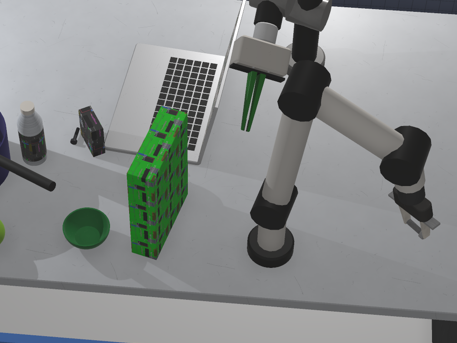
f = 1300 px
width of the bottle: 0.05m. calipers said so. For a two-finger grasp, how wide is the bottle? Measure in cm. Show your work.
Actual size = 5.0 cm (from the question)
Answer: 5.0 cm
